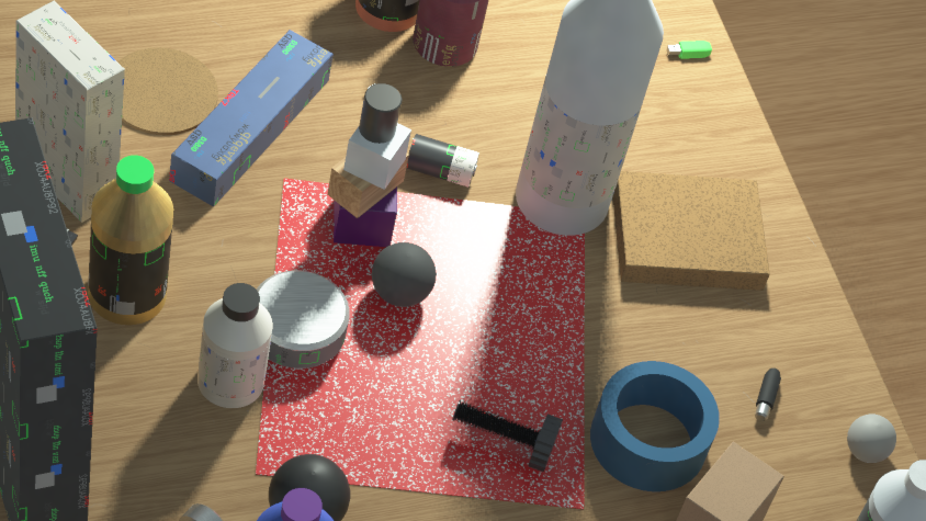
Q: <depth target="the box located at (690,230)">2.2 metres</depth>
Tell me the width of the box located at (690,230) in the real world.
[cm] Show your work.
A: Distance ≈ 220.0 cm (as stated)
Opposite edges: (616, 226), (764, 235)
Span in the image = √((764 − 616)² + (235 − 226)²) = 148 px
Focal length ≈ 2420 px
True span = distance × span in the image ÷ focal length = 220.0 × 148 ÷ 2420 = 13.5 cm
